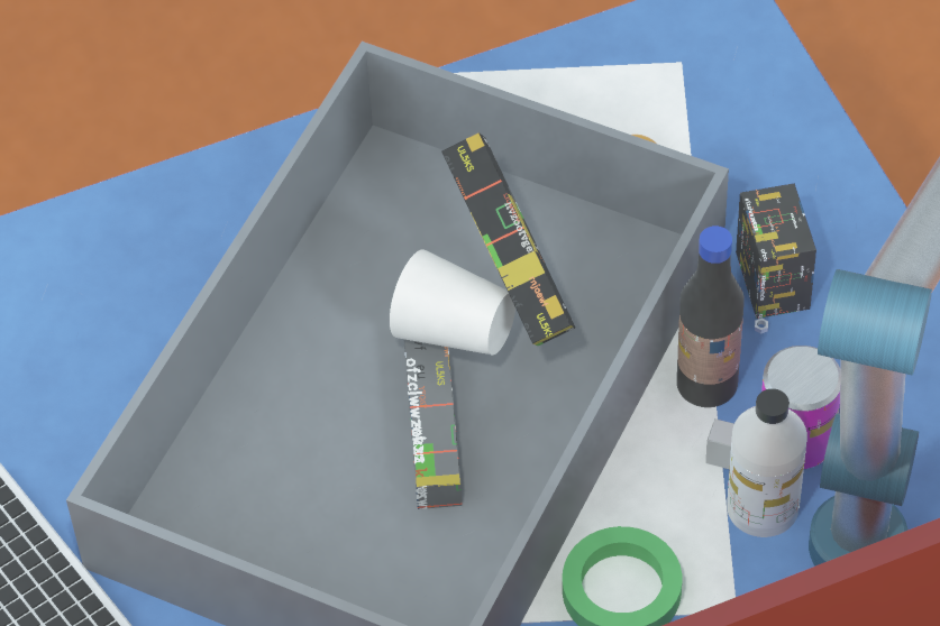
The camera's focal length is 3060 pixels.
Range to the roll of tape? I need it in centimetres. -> About 286 centimeters
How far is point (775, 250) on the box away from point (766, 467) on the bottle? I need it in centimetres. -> About 26 centimeters
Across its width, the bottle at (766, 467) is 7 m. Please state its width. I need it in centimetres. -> That 7 m doesn't fit this picture. I'd estimate 7 centimeters.
